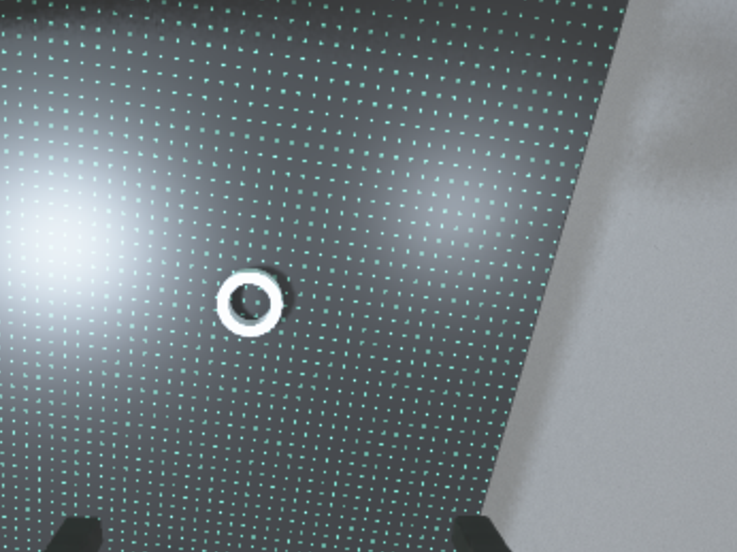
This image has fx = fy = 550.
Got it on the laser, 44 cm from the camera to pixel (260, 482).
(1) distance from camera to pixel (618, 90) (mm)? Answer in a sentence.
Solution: The distance from the camera to pixel (618, 90) is 1062mm.
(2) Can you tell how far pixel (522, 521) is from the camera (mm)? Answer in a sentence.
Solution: Pixel (522, 521) is at a depth of 1184mm.
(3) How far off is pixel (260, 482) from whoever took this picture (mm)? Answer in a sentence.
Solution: Along the camera's viewing axis, pixel (260, 482) is 440mm out.
